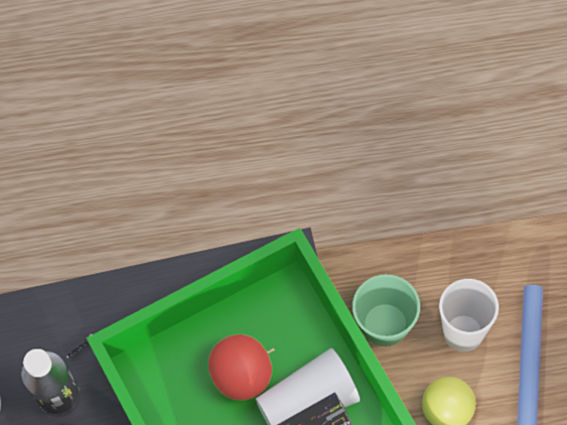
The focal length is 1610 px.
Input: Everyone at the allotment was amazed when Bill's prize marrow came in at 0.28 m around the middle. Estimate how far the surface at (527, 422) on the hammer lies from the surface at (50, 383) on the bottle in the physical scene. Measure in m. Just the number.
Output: 0.59
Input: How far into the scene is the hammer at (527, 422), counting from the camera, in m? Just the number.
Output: 1.99
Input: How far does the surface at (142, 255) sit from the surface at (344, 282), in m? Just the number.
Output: 0.84
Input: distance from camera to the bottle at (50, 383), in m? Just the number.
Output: 1.93
